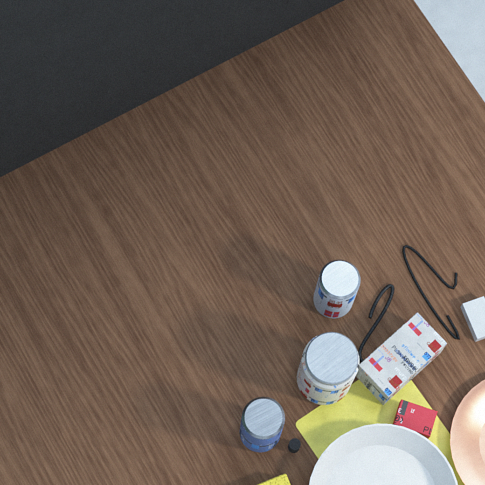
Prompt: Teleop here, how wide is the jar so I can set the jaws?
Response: Around 0.09m, I'd say.

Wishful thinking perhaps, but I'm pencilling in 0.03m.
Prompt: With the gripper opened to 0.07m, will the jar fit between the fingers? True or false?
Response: False.

